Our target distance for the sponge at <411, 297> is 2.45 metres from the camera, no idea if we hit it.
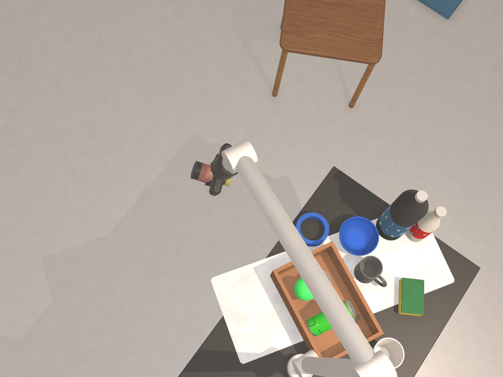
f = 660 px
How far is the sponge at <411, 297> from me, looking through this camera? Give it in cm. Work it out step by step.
Real span ≈ 7.5 cm
Opposite edges: (399, 296), (424, 297)
Span in pixels = √((424 - 399)² + (297 - 296)²) = 25 px
Depth = focal length · real span / span in pixels = 660 · 7.5 / 25 = 198.0 cm
